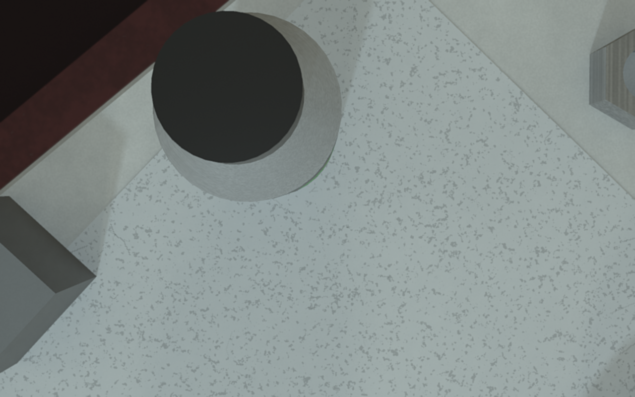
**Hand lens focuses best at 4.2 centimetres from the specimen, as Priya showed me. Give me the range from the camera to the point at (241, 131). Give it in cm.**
15.1 centimetres

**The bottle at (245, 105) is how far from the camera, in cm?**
15.1 centimetres

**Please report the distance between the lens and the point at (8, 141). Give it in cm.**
110.5 centimetres

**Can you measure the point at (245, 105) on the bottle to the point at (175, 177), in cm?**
14 centimetres

